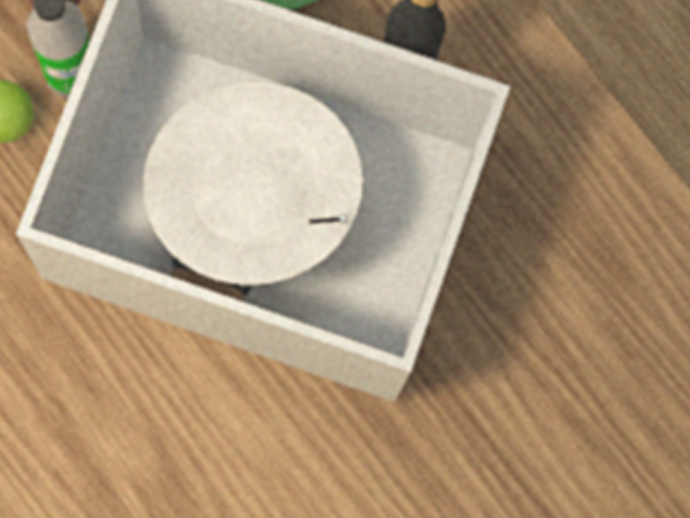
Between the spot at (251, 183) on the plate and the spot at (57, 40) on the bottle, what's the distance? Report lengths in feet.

0.8 feet.

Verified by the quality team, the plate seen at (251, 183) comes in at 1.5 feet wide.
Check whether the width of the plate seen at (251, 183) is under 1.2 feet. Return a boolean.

False

